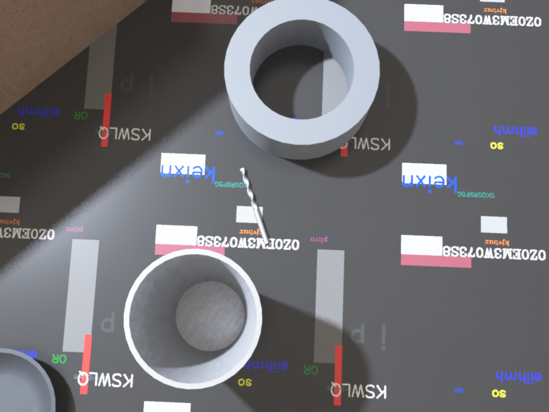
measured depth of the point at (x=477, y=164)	520 millimeters
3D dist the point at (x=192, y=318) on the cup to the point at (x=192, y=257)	100 millimeters
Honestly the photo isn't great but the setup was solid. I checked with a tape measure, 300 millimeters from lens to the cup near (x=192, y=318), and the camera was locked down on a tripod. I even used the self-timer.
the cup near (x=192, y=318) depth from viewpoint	300 millimeters
